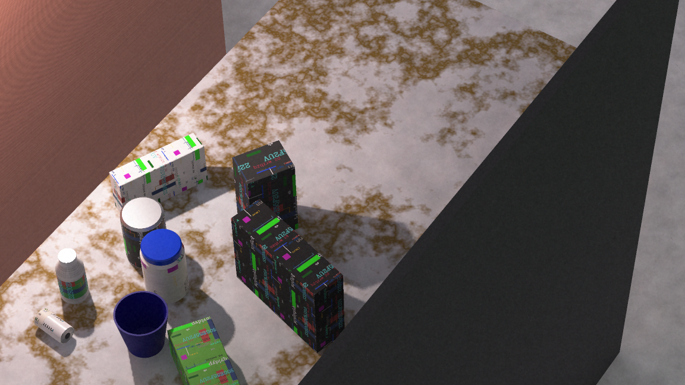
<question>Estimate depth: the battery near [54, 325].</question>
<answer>3.2 m</answer>
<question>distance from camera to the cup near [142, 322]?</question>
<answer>3.23 m</answer>
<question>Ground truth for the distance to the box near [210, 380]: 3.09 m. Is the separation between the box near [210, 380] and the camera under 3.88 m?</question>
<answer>Yes</answer>
